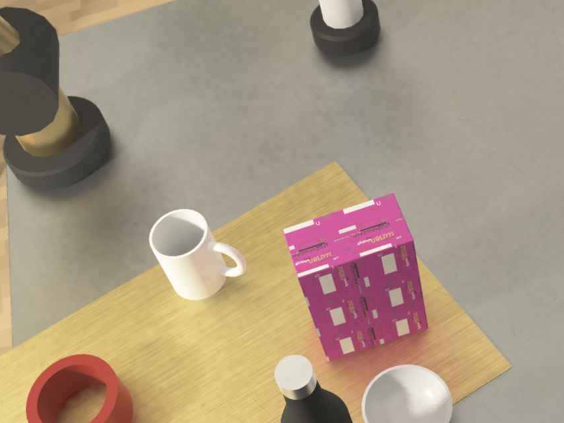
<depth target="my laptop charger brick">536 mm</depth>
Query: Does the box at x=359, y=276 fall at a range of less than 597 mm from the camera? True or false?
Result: false
